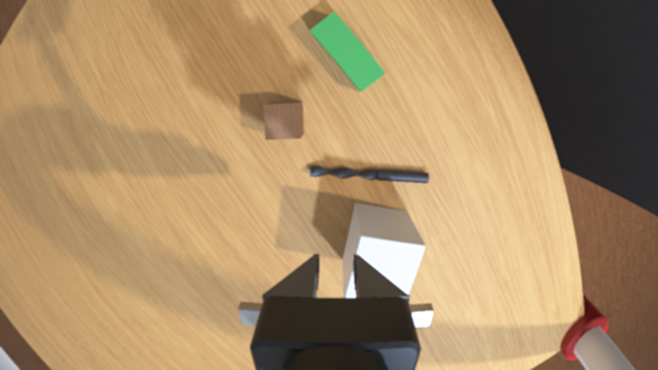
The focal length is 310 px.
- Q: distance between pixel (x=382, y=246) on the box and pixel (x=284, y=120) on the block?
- The distance from pixel (x=382, y=246) on the box to pixel (x=284, y=120) on the block is 120 millimeters.
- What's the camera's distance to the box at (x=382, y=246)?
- The box at (x=382, y=246) has a depth from the camera of 222 millimeters.
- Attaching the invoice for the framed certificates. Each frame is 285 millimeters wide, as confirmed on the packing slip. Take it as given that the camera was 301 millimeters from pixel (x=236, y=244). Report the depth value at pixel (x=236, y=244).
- Pixel (x=236, y=244) has a depth from the camera of 301 millimeters.
